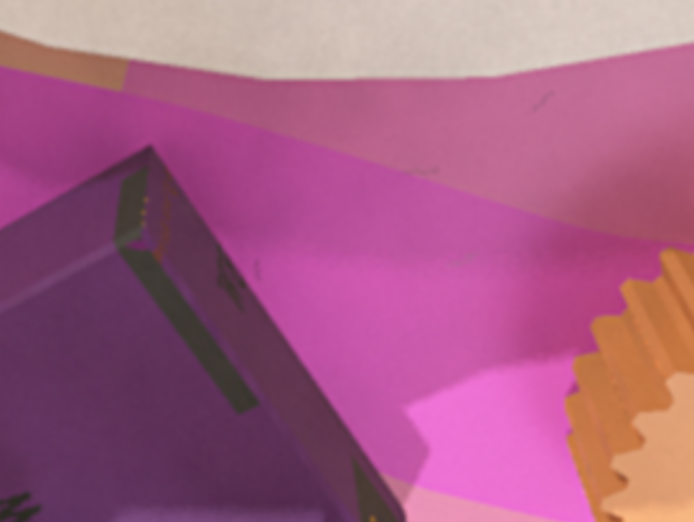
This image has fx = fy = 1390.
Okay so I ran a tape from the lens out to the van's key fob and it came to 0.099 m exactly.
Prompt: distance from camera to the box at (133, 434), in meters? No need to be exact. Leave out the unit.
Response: 0.16

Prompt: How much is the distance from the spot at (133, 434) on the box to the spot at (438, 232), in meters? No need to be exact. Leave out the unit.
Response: 0.05

